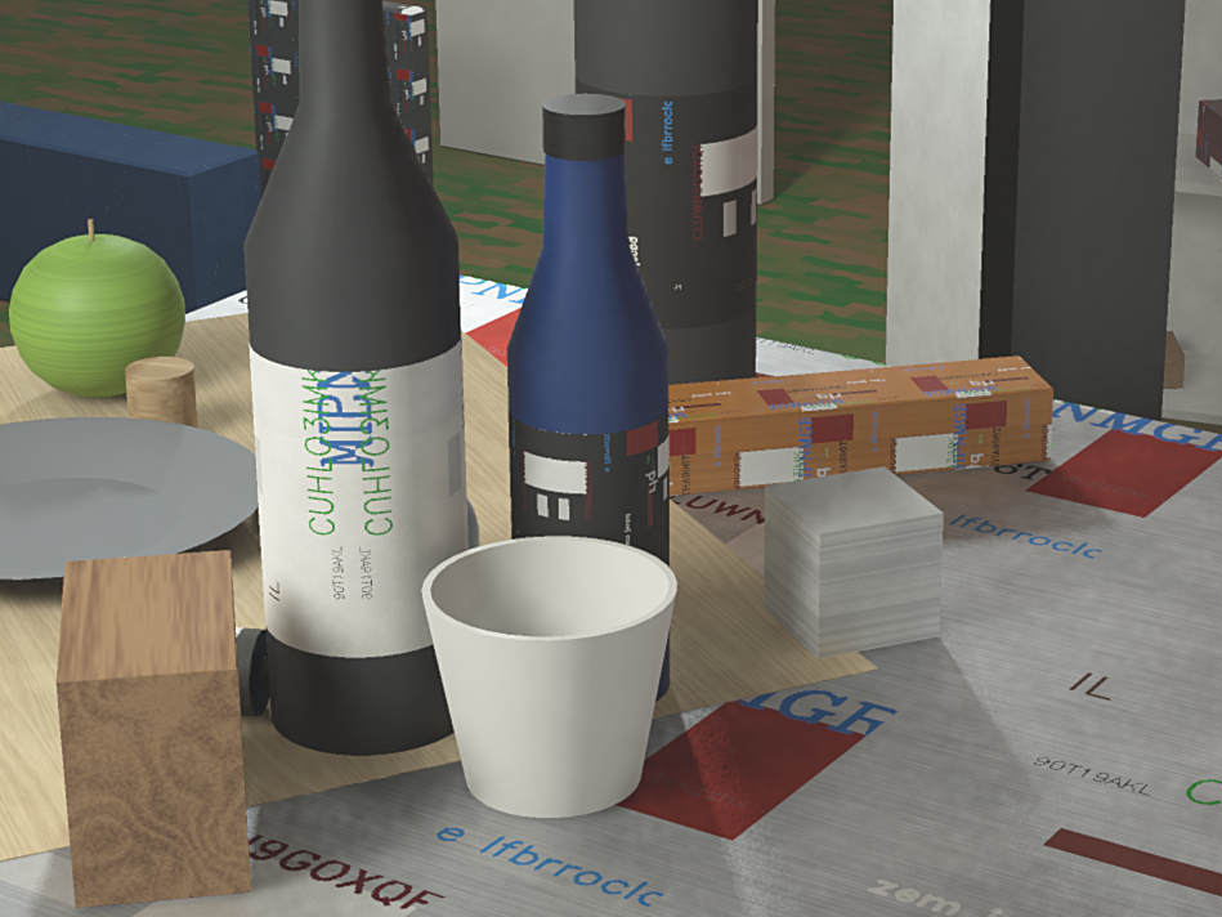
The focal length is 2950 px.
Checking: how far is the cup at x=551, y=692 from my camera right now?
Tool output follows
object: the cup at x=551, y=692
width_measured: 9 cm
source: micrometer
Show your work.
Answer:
Actual span = 9.0 cm (as stated)
Edges: (442, 677), (658, 677)
Span in pixels = 658 - 442 = 216 px
Depth = focal length × actual span / span in pixels = 2950 × 9.0 / 216 = 122.9 cm
